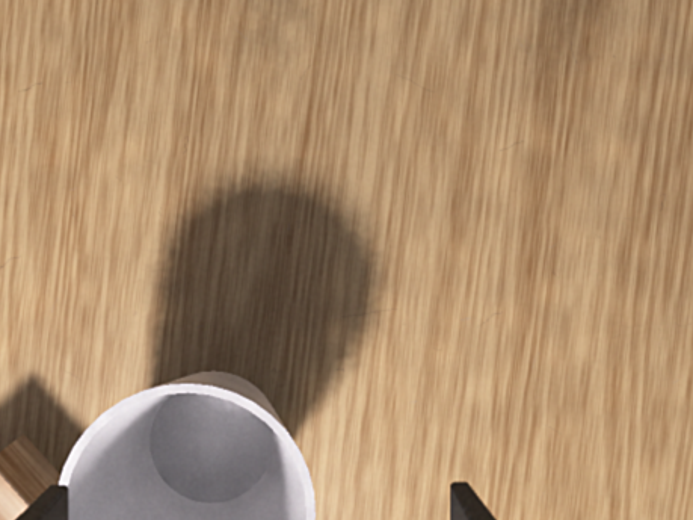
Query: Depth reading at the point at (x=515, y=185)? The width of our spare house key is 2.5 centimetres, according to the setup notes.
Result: Roughly 30.5 centimetres from the viewpoint.
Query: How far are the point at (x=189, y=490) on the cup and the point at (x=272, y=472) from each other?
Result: Around 4.1 centimetres, point to point.
